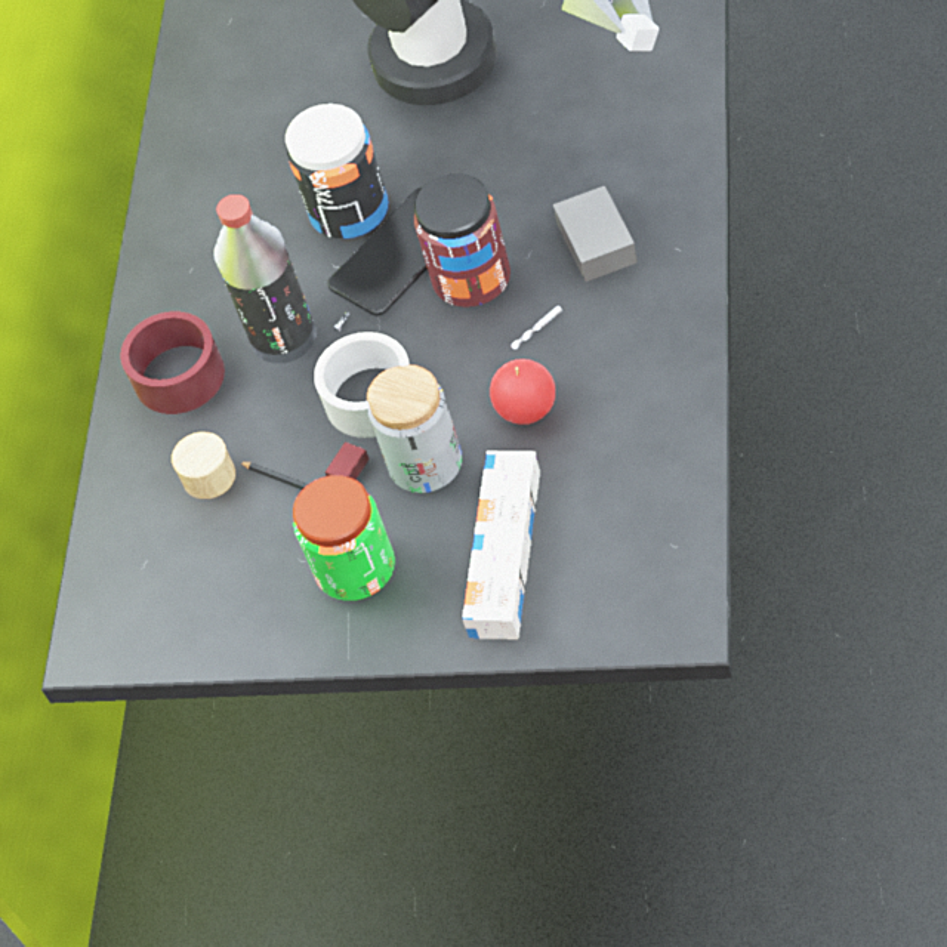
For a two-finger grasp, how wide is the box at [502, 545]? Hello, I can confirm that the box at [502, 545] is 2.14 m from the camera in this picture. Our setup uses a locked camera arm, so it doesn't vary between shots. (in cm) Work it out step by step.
Depth ≈ 214.0 cm (given)
Opposite edges: (474, 541), (528, 548)
Size in pixels = √((528 − 474)² + (548 − 541)²) = 54 px
Focal length ≈ 2320 px
Real size = depth × size in pixels / focal length = 214.0 × 54 / 2320 = 5.0 cm
